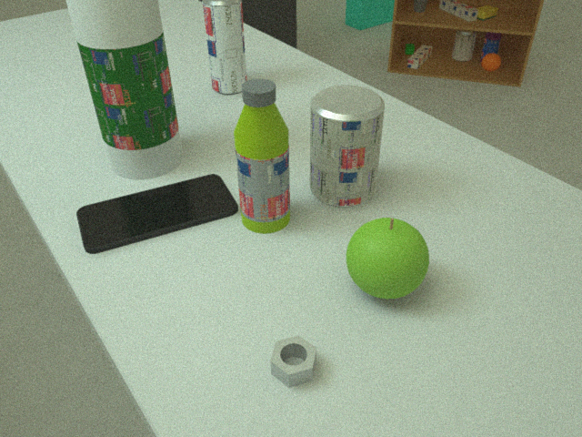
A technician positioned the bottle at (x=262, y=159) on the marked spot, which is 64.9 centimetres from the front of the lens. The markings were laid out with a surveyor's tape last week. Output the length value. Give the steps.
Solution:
Depth ≈ 64.9 cm (given)
Edges: (260, 79), (263, 233)
Apparent size = √((263 - 260)² + (233 - 79)²) = 154 px
Focal length ≈ 530 px
Physical size = depth · apparent size / focal length = 64.9 · 154 / 530 = 18.9 cm
